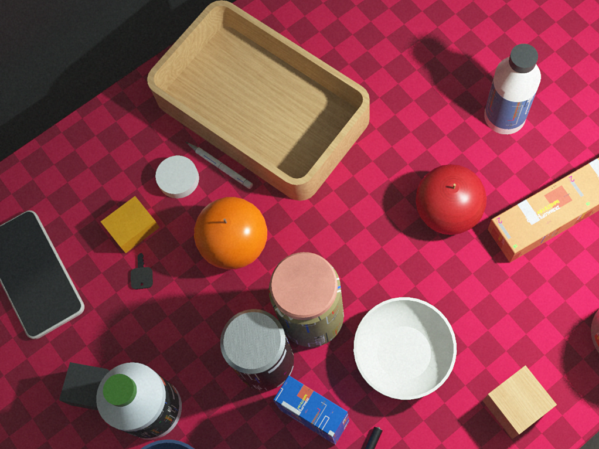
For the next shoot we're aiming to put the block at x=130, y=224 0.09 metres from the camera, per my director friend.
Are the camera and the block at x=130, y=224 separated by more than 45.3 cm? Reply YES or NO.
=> YES
